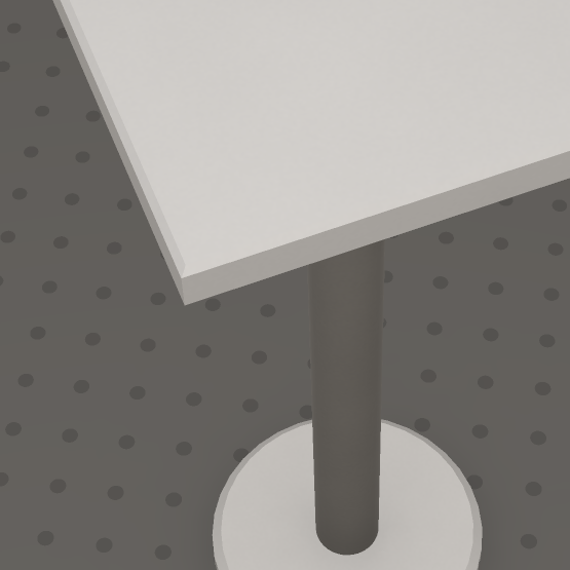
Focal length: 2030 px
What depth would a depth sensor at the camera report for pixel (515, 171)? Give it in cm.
25.9

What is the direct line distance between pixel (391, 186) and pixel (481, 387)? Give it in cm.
21.4

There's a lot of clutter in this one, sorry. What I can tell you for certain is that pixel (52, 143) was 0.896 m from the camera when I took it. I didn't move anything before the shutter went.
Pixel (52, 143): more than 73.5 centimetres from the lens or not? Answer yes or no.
Yes.

